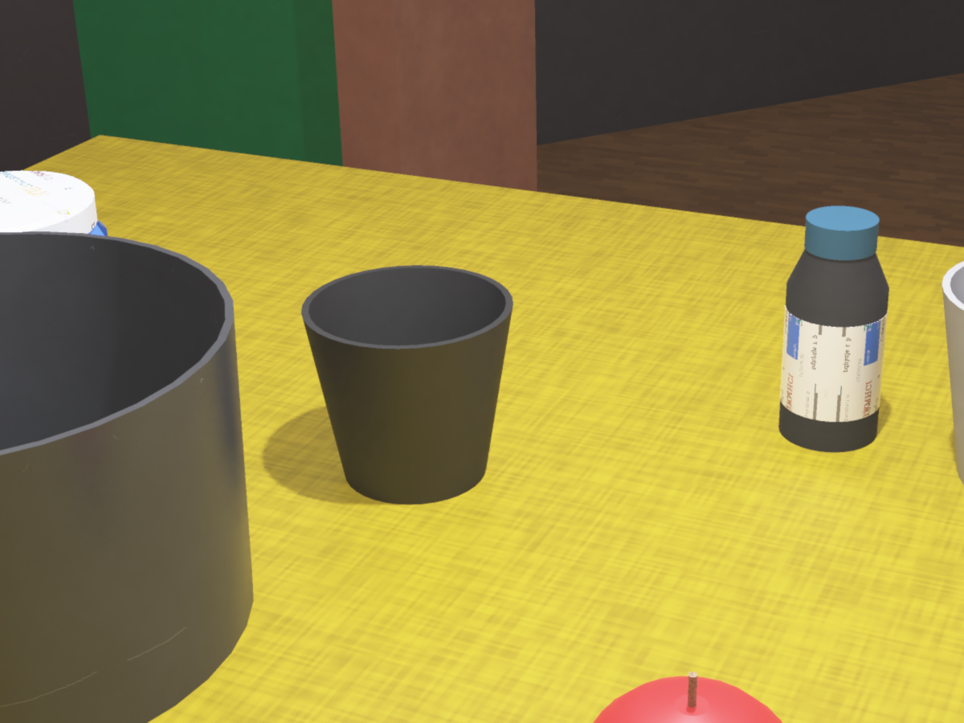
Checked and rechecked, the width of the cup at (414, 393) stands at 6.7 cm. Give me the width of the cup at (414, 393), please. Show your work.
Actual span ~ 6.7 cm (from the question)
There's nothing to calculate: the width is 6.7 cm.
